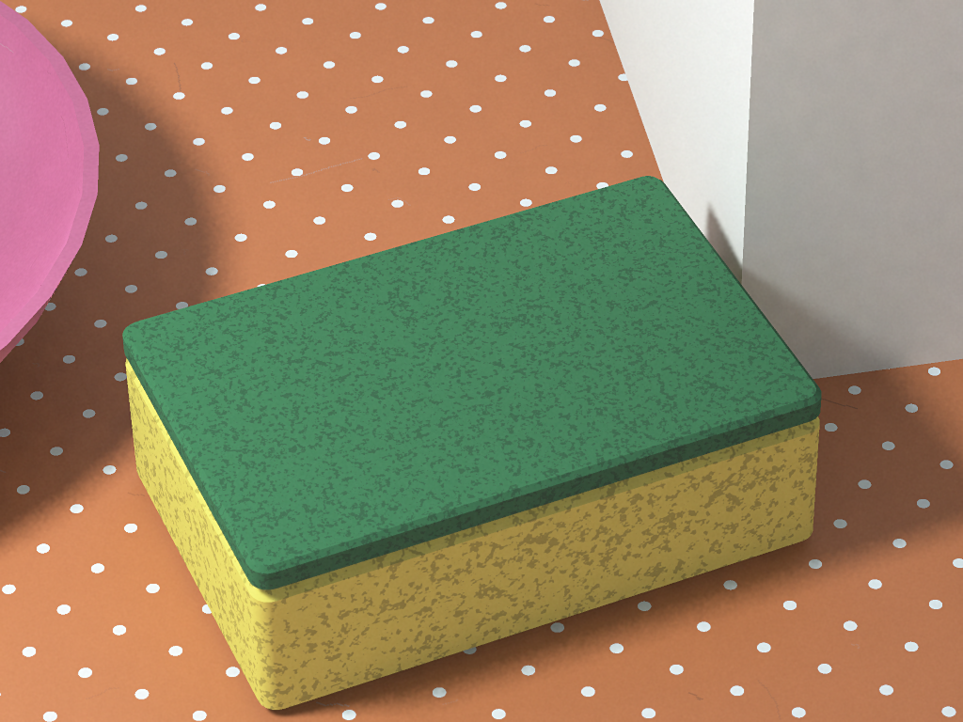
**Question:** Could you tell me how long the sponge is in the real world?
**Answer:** Around 11.9 centimetres.

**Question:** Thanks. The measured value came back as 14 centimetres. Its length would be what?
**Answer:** 14 centimetres.

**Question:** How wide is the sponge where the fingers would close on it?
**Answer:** Around 9.3 centimetres.

